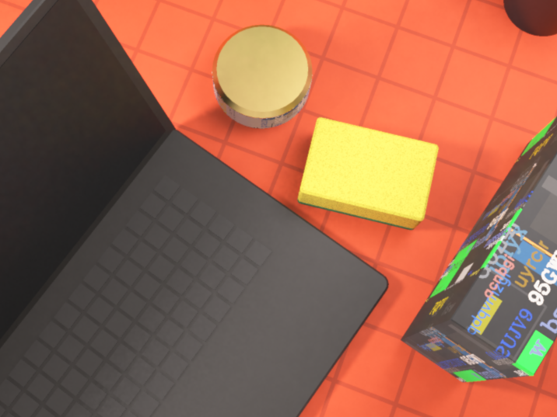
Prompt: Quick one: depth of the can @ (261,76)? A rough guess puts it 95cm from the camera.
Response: 68.2cm

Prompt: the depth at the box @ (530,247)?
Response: 51.9cm

